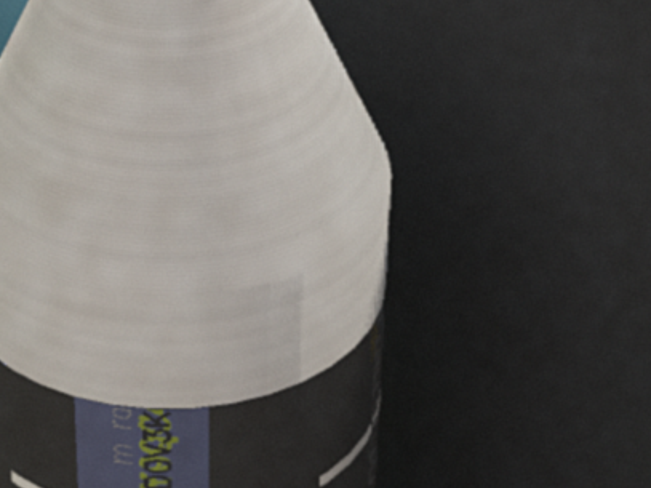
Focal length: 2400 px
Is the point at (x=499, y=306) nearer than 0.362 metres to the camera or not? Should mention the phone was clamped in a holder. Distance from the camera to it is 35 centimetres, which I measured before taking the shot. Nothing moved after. Yes.
